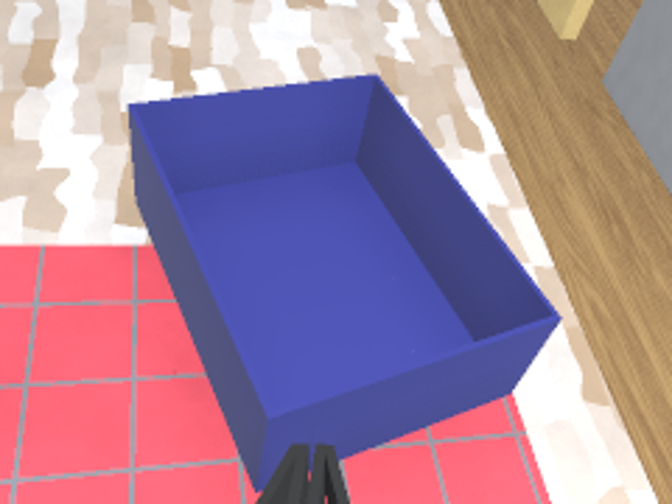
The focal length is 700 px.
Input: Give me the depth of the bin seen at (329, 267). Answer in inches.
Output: 16.3 inches.
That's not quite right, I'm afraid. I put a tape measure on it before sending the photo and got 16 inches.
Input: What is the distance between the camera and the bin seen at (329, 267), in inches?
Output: 16 inches.
